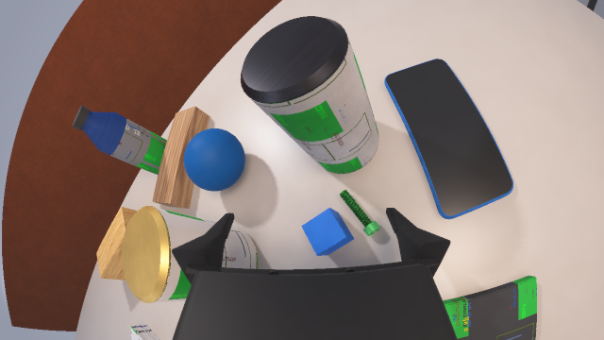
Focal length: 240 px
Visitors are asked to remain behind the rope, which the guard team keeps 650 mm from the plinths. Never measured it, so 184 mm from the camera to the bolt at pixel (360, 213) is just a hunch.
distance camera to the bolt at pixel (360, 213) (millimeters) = 183
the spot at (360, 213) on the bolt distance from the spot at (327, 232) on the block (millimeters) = 33
